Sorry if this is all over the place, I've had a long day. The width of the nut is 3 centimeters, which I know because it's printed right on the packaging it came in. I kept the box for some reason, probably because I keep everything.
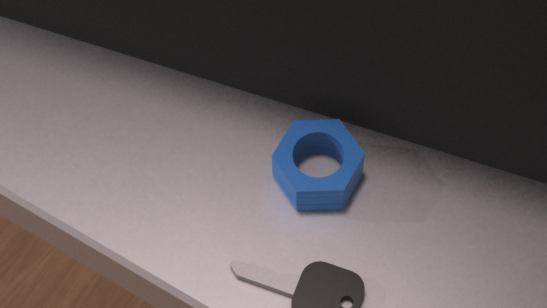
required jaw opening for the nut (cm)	3
